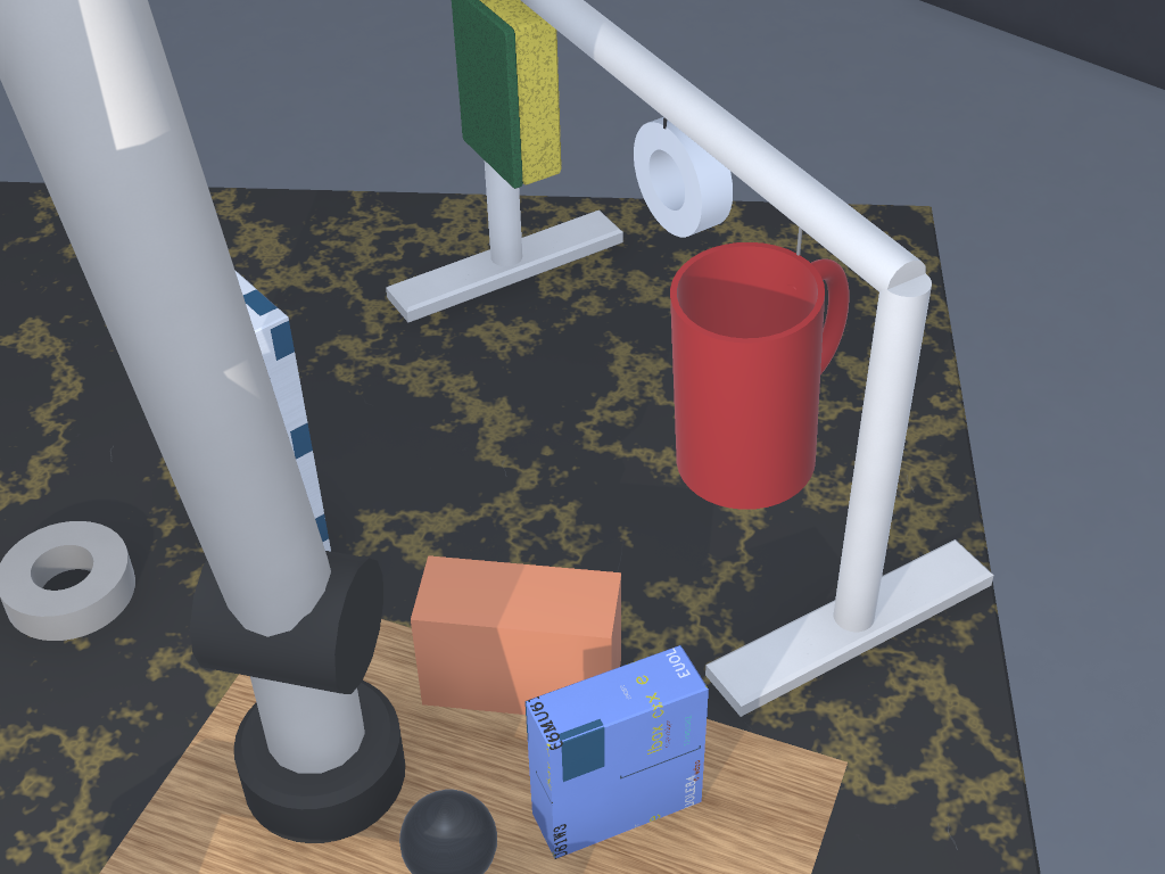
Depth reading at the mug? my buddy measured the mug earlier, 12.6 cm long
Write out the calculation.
Real size = 12.6 cm (your figure)
Opposite edges: (759, 242), (759, 508)
Size in pixels = 508 − 242 = 266 px
Focal length ≈ 1560 px
Depth = focal length × real size / size in pixels = 1560 × 12.6 / 266 = 73.9 cm
